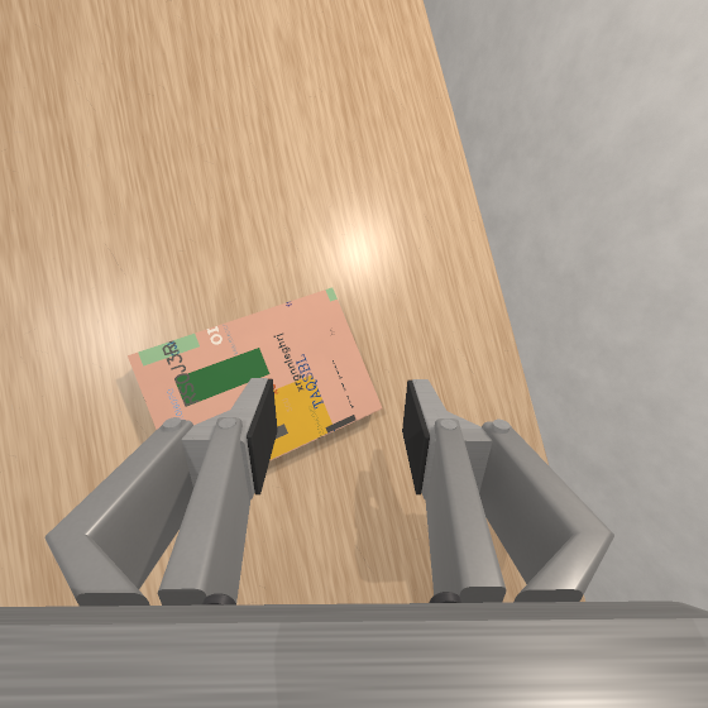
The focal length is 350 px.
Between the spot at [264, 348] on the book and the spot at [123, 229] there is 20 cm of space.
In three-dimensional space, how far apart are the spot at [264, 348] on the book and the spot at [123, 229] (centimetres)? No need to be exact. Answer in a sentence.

Measured point to point, the spot at [264, 348] on the book and the spot at [123, 229] are 20 cm apart.

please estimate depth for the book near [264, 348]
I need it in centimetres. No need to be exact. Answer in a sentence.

Seen from the camera, the book near [264, 348] lies at a depth of 37 cm.

